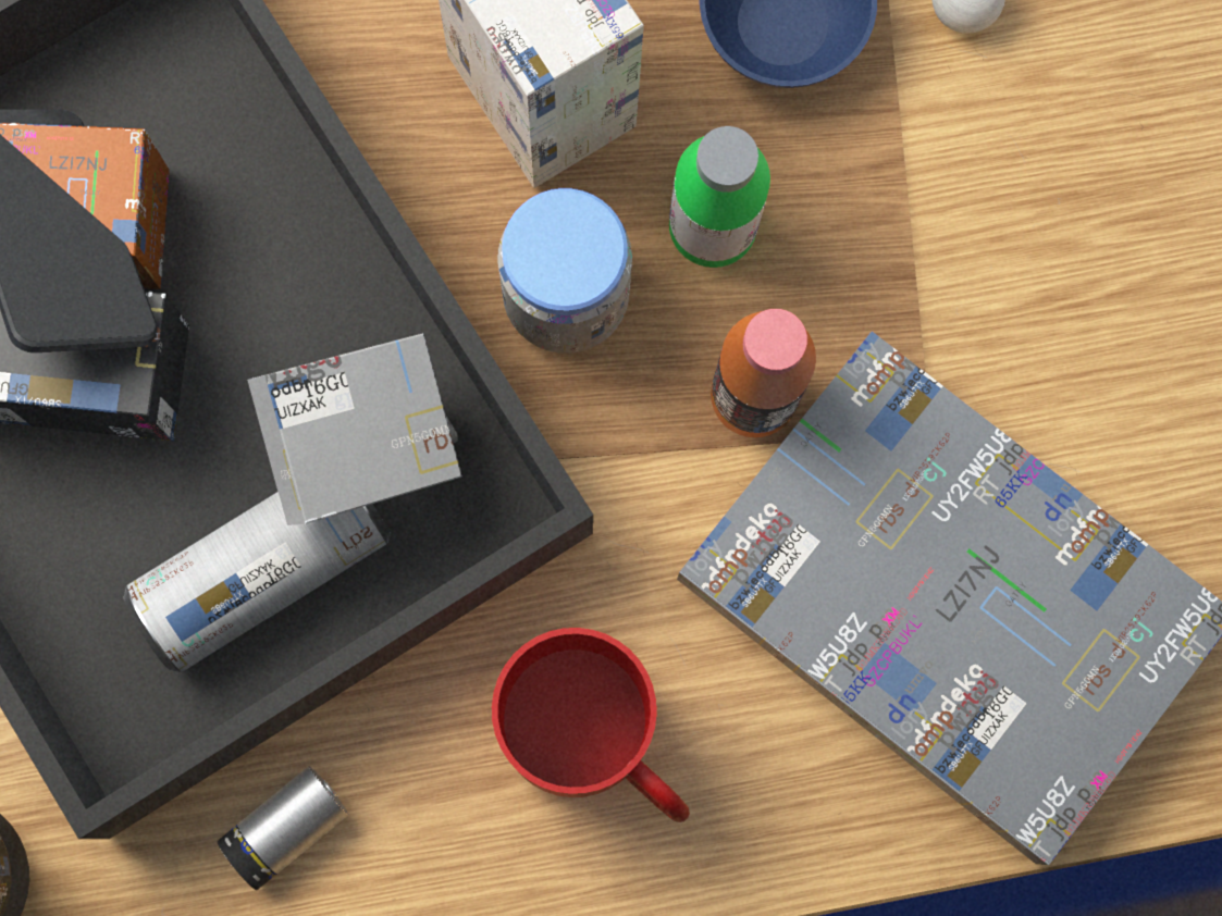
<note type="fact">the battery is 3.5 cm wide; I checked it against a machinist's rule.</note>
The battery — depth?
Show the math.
Physical size: about 3.5 cm (from the question)
Opposite edges: (262, 803), (302, 852)
Apparent size = sqrt((302 - 262)^2 + (852 - 803)^2) = 63 px
Focal length: about 2320 px
Depth = focal length * physical size / apparent size = 2320 * 3.5 / 63 = 128.9 cm
